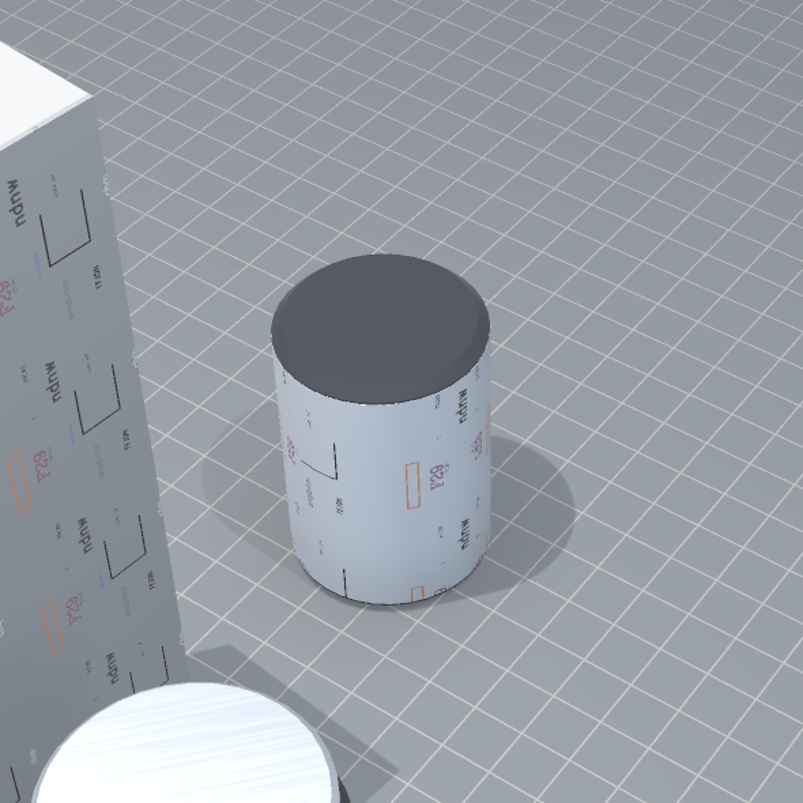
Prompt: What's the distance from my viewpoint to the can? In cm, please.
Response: 68.8 centimeters

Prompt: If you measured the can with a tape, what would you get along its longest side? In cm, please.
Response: 12.6 centimeters

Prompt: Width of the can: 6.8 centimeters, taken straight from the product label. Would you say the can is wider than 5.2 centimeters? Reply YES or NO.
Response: YES

